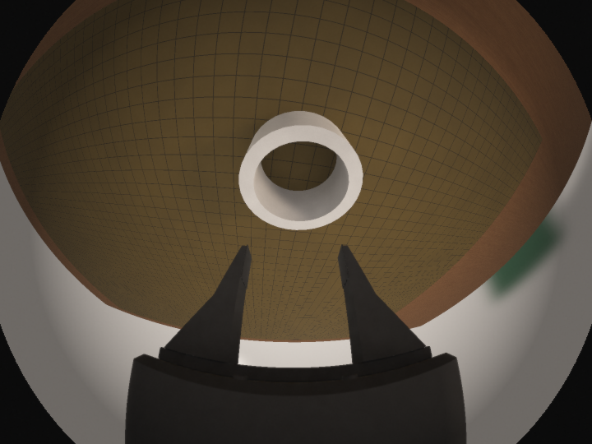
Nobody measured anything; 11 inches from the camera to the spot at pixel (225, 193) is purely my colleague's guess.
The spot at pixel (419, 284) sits 16.6 inches from the camera.
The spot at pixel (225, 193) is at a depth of 8.3 inches.
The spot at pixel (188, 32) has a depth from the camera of 3.5 inches.
